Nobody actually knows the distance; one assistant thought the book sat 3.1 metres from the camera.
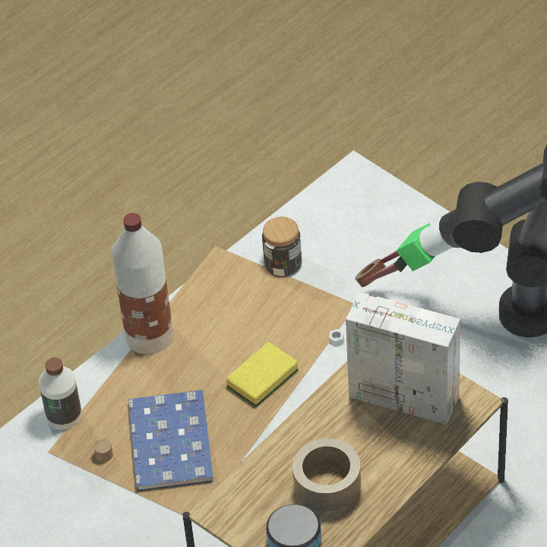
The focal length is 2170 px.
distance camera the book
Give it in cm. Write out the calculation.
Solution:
Physical size: about 13.0 cm
Edges: (132, 444), (207, 436)
Size in the image = sqrt((207 - 132)^2 + (444 - 436)^2) = 75 px
Depth = focal length * physical size / size in the image = 2170 * 13.0 / 75 = 376.1 cm
